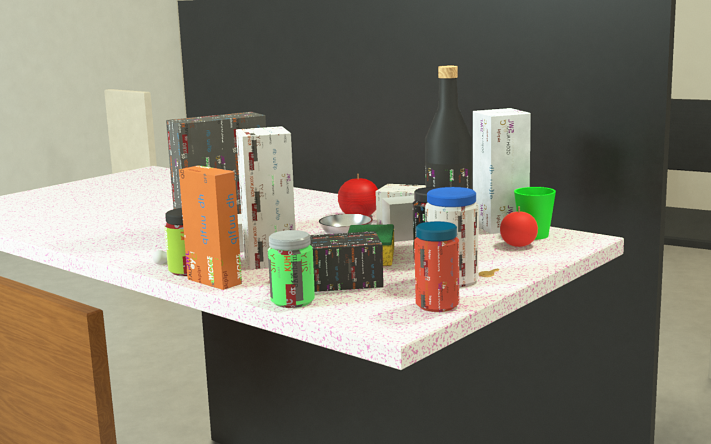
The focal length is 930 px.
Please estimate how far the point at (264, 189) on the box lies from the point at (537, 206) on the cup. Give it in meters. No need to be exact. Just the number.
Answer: 0.5
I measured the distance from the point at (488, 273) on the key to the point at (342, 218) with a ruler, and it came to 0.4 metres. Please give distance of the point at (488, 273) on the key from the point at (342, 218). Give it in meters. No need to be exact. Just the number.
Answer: 0.4
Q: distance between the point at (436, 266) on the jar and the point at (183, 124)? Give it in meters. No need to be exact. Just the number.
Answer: 0.6
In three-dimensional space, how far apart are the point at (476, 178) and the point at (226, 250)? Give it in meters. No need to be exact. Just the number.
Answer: 0.6
